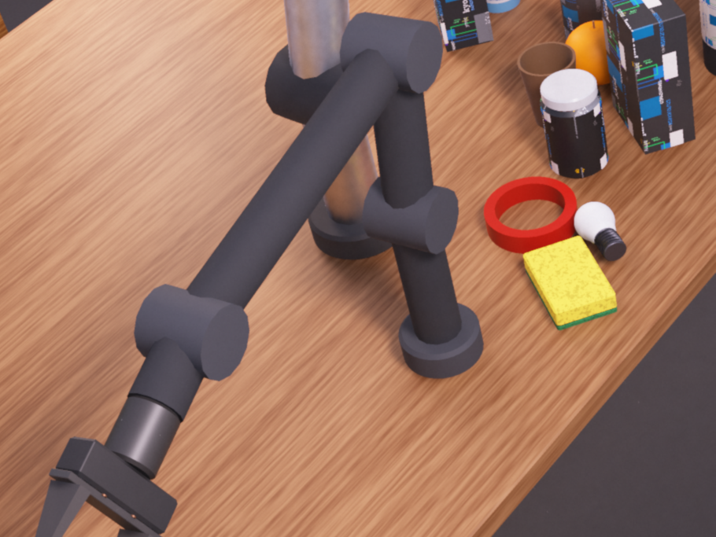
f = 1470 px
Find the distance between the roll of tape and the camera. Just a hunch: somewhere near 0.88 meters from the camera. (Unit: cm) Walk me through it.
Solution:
Physical size ≈ 10.1 cm
Edges: (486, 227), (575, 198)
Size in pixels = √((575 − 486)² + (227 − 198)²) = 94 px
Depth = focal length × physical size ÷ size in pixels = 1470 × 10.1 ÷ 94 = 157.9 cm
